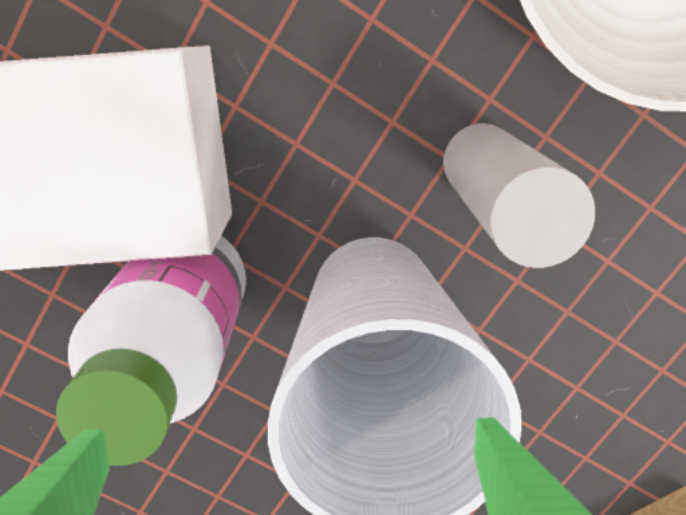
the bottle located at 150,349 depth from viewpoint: 193mm
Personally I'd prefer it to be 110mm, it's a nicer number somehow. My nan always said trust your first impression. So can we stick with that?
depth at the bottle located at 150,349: 193mm
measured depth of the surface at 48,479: 113mm
